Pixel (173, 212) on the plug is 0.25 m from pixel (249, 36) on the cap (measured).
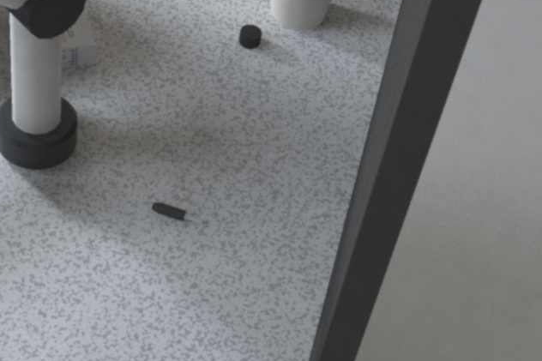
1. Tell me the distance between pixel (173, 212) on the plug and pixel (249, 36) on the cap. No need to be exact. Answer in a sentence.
Taking depth into account, pixel (173, 212) on the plug and pixel (249, 36) on the cap are 0.25 m apart.
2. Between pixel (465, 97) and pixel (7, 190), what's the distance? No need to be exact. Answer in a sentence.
The segment joining pixel (465, 97) and pixel (7, 190) has a length of 1.7 m.
